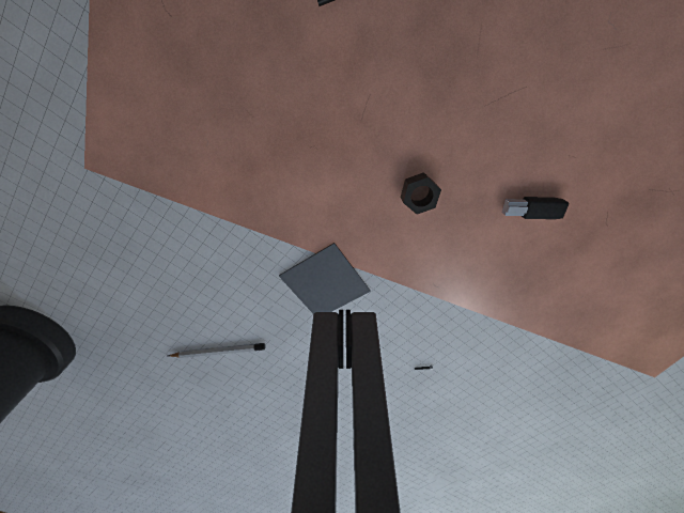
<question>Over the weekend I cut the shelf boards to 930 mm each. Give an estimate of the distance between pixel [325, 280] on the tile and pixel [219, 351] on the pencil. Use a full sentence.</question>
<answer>Going straight from pixel [325, 280] on the tile to pixel [219, 351] on the pencil covers 141 mm.</answer>
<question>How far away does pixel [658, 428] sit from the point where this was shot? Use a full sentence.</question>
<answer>Pixel [658, 428] sits 418 mm from the camera.</answer>
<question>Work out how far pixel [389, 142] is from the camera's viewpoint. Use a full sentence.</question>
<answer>Relative to the camera, pixel [389, 142] sits at a depth of 236 mm.</answer>
